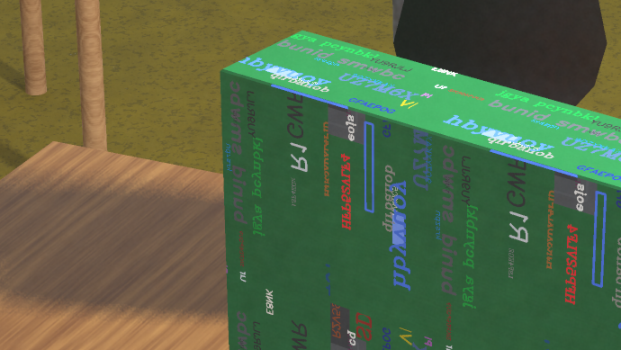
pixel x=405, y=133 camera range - 93 cm
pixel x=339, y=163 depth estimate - 95 cm
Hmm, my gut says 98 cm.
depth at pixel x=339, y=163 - 95 cm
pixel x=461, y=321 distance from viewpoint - 94 cm
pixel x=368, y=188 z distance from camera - 95 cm
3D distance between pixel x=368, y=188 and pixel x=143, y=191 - 58 cm
